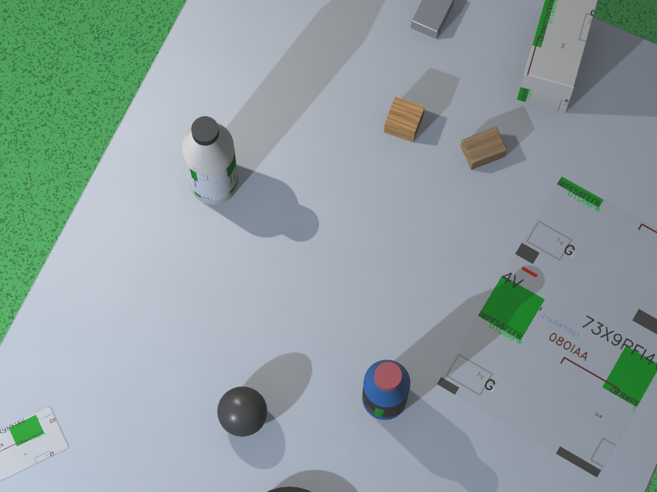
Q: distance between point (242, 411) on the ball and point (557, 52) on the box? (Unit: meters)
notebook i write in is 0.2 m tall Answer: approx. 0.56 m
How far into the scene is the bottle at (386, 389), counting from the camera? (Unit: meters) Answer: approx. 1.98 m
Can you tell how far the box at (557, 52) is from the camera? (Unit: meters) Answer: approx. 2.13 m
